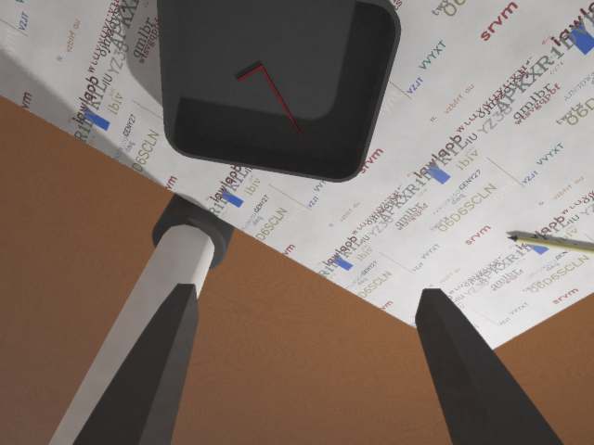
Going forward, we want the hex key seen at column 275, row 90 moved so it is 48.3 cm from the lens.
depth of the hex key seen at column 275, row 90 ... 36.8 cm
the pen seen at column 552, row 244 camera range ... 44.7 cm
